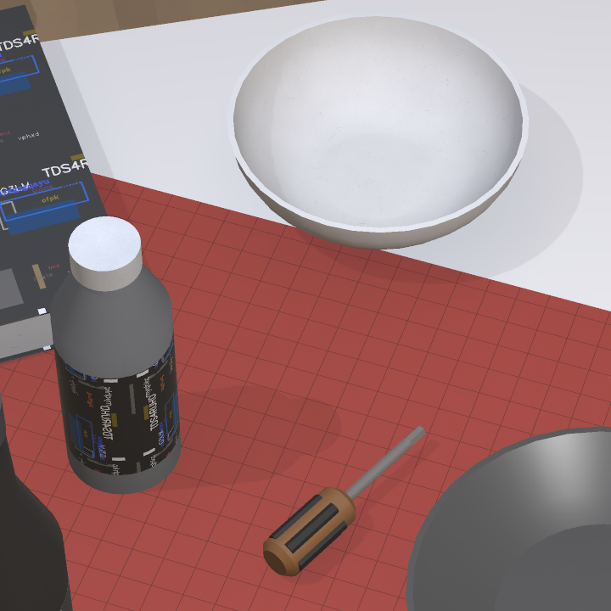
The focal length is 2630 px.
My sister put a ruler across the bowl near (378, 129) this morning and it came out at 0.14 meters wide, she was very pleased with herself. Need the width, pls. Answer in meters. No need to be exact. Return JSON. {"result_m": 0.14}
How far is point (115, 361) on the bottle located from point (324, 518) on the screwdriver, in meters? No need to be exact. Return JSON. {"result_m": 0.12}
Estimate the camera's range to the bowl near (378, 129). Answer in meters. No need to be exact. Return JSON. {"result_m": 1.28}
